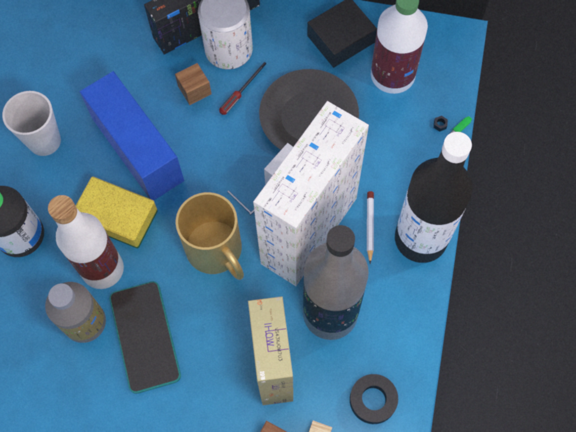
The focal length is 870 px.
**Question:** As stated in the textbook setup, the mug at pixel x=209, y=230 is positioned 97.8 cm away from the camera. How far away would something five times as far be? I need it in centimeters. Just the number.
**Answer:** 489

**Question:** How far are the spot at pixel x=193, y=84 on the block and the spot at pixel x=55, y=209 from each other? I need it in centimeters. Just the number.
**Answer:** 28.4

